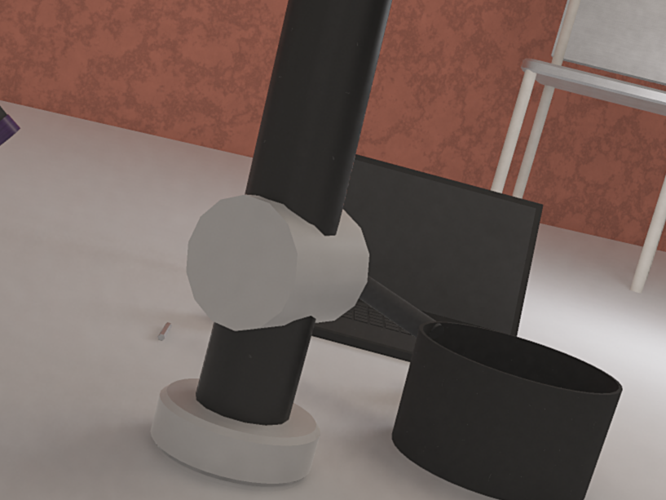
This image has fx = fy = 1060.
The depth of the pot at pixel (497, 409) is 79.5 cm.
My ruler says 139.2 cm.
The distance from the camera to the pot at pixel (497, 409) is 139.2 cm.
